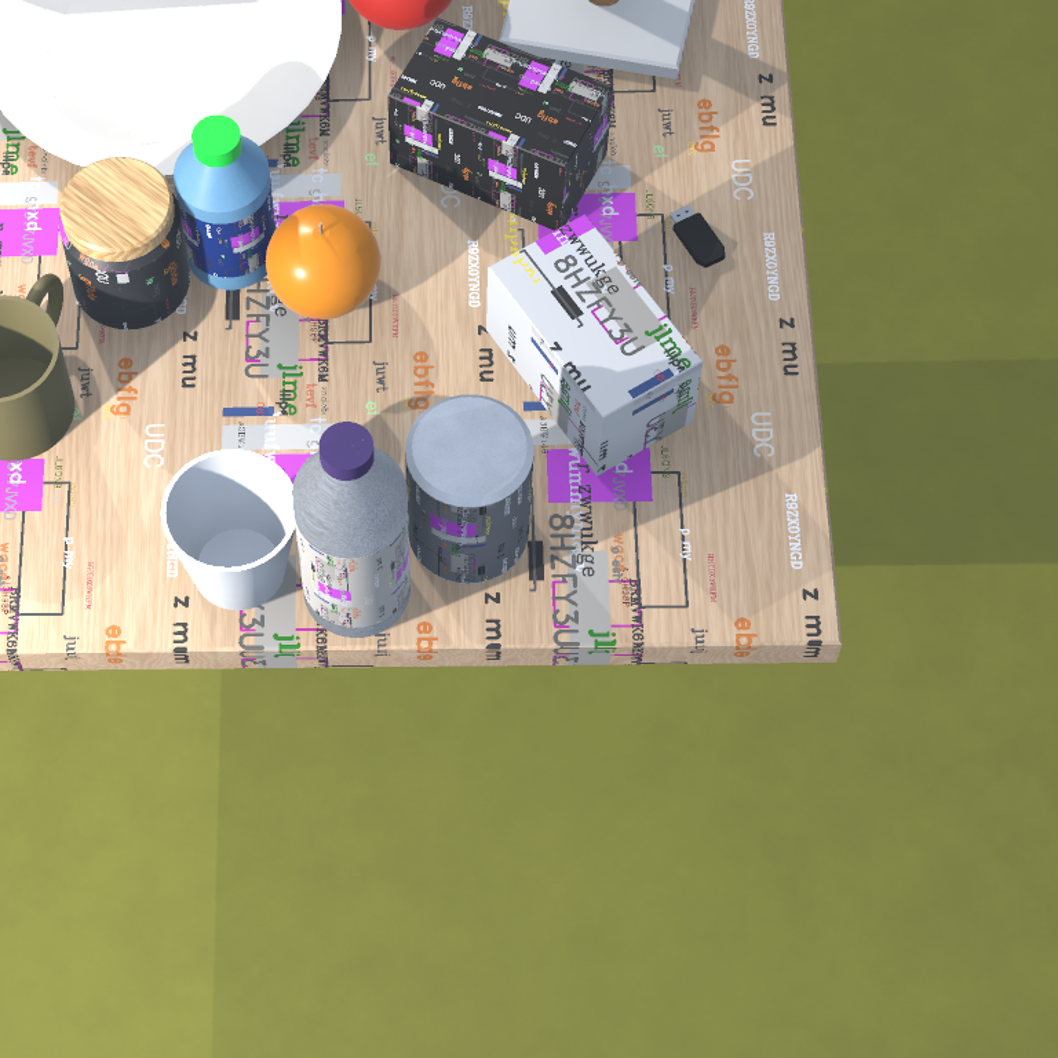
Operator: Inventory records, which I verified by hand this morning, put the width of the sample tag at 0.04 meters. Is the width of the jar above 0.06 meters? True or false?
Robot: true
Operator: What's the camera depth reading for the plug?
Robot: ~1.65 meters
